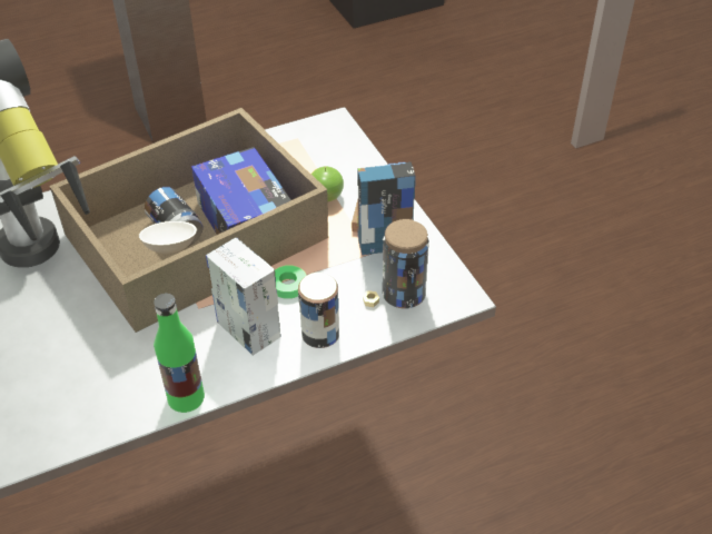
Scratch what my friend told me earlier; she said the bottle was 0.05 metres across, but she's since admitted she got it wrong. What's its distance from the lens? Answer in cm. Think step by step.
True size ≈ 5.7 cm
Edge pixels: (157, 357), (195, 348)
Size in pixels = sqrt((195 - 157)^2 + (357 - 348)^2) = 39 px
Focal length ≈ 960 px
Depth = focal length * true size / size in pixels = 960 * 5.7 / 39 = 140.3 cm
